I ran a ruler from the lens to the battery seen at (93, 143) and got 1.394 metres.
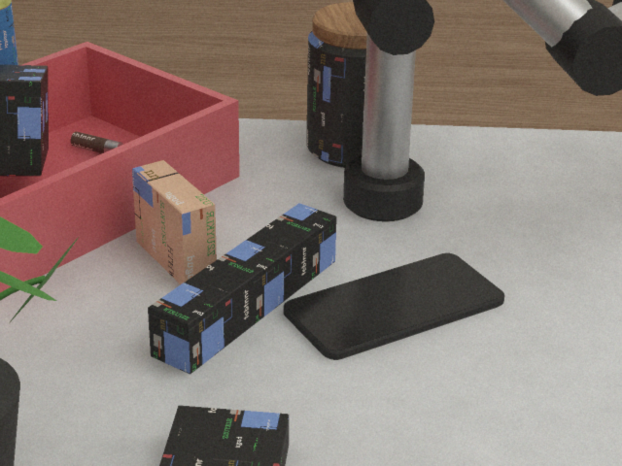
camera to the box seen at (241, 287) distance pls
1.082 metres

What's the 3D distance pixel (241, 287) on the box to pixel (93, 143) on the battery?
0.391 metres

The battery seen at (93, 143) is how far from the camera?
1.394 metres

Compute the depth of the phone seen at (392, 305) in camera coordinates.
1.135 metres

